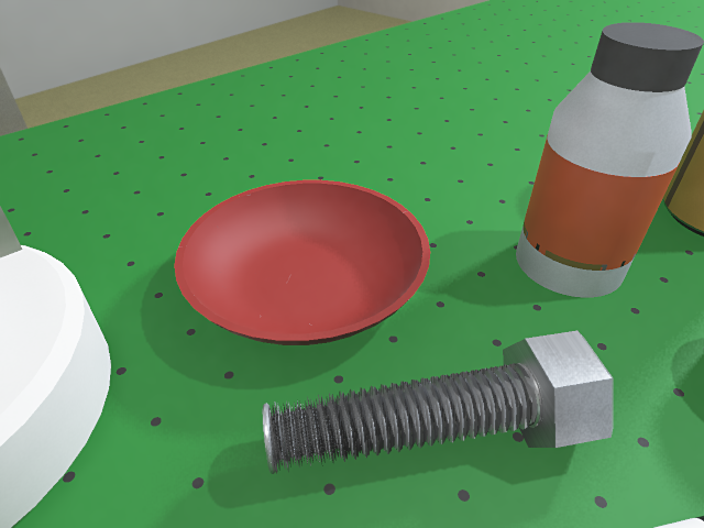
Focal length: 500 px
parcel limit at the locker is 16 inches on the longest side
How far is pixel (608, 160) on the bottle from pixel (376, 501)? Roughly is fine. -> 5 inches.
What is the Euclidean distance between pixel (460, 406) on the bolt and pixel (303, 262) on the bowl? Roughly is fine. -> 4 inches.
